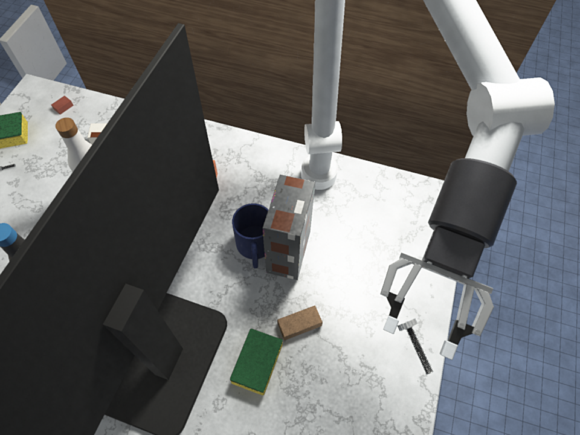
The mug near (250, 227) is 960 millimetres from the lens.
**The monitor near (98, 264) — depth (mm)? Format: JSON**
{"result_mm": 528}

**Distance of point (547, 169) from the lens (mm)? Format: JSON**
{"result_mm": 1984}

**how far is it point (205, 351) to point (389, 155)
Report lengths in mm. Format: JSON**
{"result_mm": 708}

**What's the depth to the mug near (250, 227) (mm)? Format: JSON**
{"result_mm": 960}

